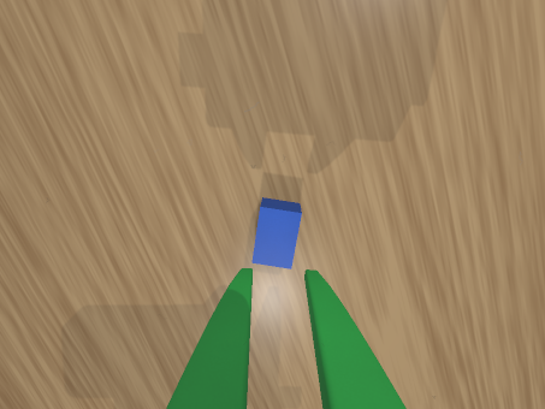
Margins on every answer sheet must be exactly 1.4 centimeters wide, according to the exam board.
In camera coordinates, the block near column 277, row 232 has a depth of 18.9 centimeters.
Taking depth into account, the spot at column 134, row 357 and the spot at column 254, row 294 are 10.8 centimeters apart.
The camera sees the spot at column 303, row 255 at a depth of 21.5 centimeters.
